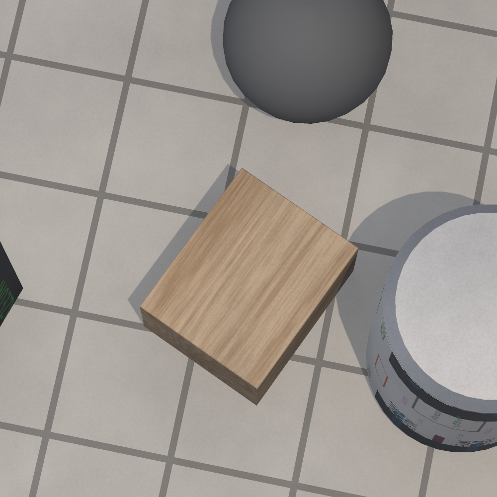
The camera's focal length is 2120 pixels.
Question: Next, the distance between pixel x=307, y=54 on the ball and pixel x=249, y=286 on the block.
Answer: Looks like 9 centimeters.

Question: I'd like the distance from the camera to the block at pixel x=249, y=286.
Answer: It's 80.1 centimeters away.

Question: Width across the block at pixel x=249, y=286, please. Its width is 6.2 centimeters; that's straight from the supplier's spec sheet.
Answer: 6.2 centimeters

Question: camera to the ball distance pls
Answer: It's 80 centimeters away.

